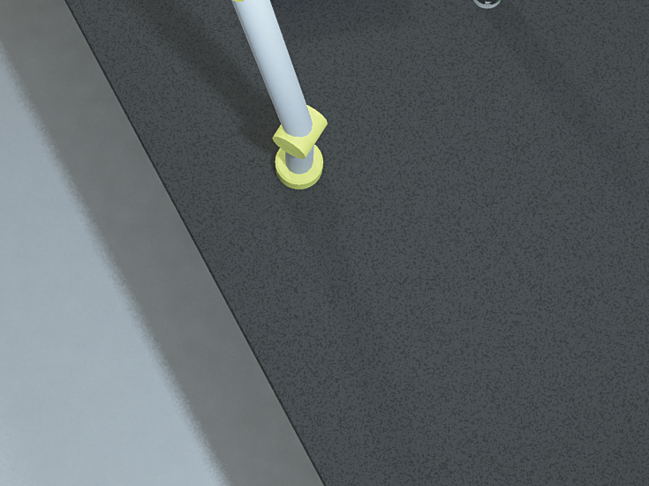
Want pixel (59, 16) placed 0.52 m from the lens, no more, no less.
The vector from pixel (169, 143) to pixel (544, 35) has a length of 0.67 m.
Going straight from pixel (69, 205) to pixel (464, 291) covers 1.1 m.
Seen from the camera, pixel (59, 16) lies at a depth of 3.21 m.
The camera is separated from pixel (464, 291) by 2.34 m.
